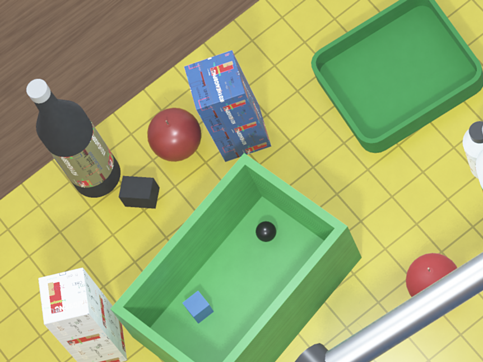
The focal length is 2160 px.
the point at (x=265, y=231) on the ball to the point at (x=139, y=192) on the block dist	0.21 metres
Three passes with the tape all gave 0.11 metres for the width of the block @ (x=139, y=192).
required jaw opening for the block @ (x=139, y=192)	0.11 metres
